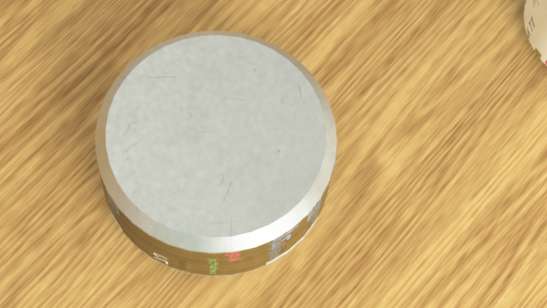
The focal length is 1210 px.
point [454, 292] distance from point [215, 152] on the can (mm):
101
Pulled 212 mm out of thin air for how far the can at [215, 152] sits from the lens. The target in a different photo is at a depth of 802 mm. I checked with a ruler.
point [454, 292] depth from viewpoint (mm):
441
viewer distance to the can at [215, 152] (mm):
419
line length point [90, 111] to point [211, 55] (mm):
58
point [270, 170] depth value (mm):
418
